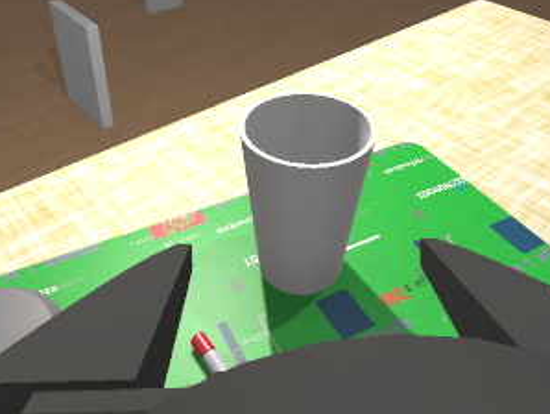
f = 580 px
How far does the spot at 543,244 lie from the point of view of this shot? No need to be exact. About 0.42 m.
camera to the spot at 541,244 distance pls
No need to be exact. I'd estimate 0.42 m.
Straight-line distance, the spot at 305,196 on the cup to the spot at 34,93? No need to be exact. 2.28 m or so.
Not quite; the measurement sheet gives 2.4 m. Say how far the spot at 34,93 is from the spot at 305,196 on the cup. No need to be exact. Based on your figure, 2.4 m.
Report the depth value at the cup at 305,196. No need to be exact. 0.34 m from the camera.
